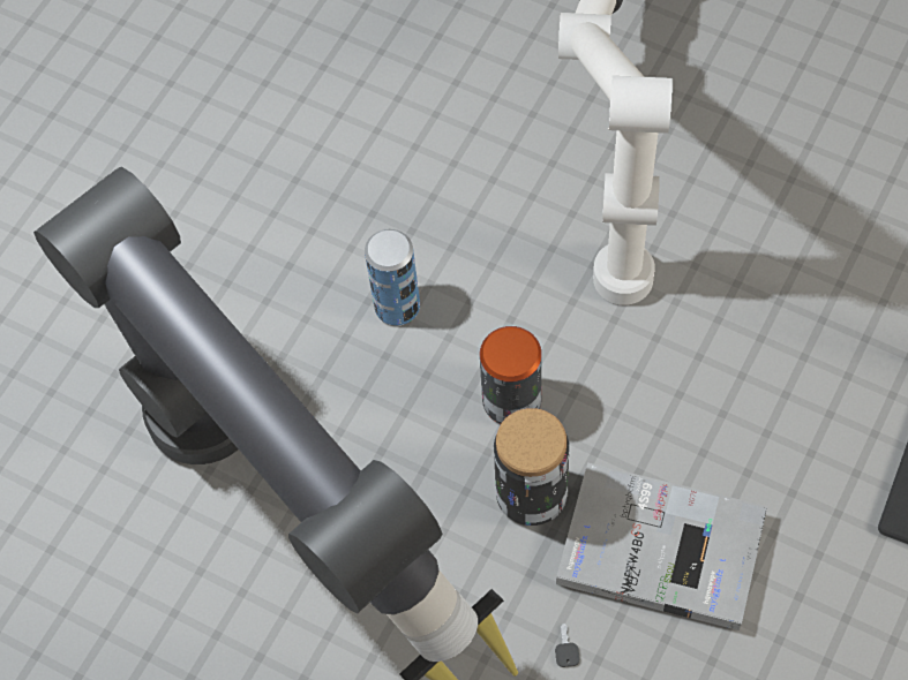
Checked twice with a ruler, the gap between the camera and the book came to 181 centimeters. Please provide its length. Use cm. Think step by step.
Depth ≈ 181.0 cm (as stated)
Opposite edges: (571, 523), (752, 568)
Span in pixels = √((752 − 571)² + (568 − 523)²) = 187 px
Focal length ≈ 1710 px
Physical span = depth × span in pixels ÷ focal length = 181.0 × 187 ÷ 1710 = 19.8 cm
